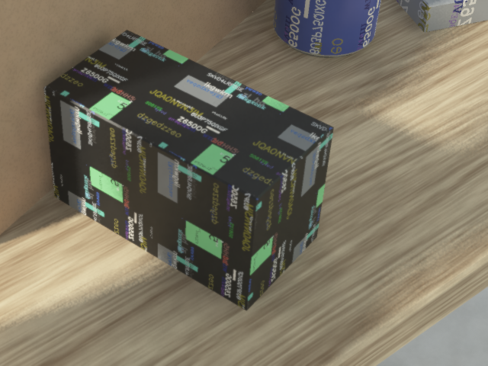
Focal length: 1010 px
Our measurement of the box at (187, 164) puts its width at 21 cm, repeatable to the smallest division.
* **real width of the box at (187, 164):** 21 cm.
